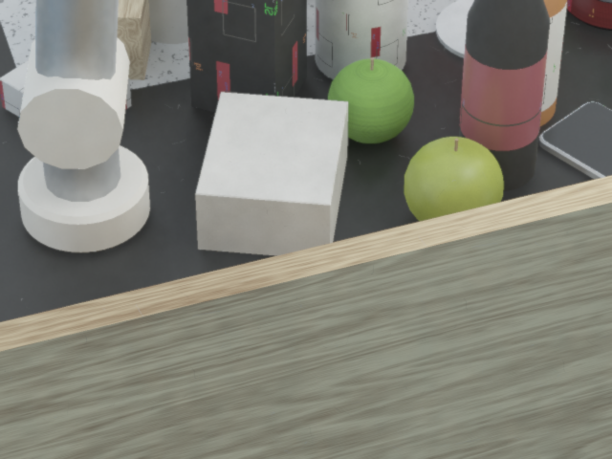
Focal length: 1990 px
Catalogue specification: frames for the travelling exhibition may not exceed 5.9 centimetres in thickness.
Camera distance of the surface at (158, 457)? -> It's 108 centimetres away.
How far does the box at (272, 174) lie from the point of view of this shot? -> Its depth is about 143.6 centimetres.
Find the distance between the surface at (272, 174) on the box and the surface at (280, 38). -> Around 13.4 centimetres, point to point.
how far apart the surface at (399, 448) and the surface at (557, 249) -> roughly 15.5 centimetres
